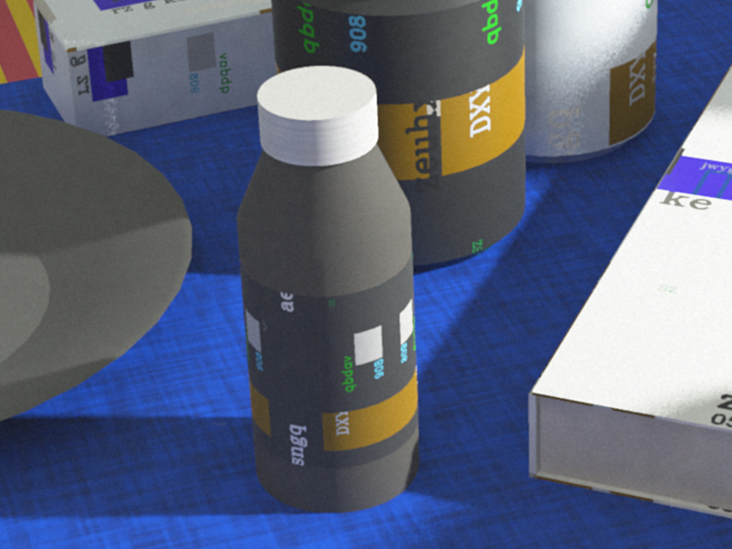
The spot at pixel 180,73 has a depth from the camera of 33.4 in.
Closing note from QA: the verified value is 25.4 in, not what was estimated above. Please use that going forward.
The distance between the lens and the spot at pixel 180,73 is 25.4 in.
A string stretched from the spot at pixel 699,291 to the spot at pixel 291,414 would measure 3.9 in.
